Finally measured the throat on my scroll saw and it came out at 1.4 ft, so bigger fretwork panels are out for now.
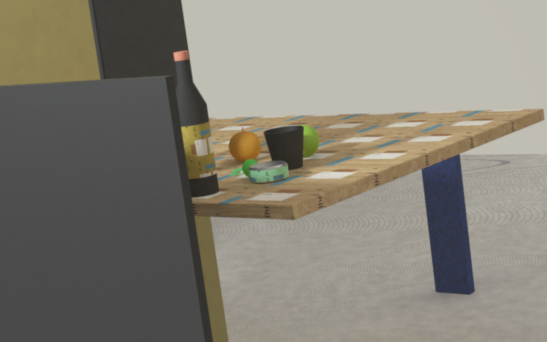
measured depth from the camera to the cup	9 ft.
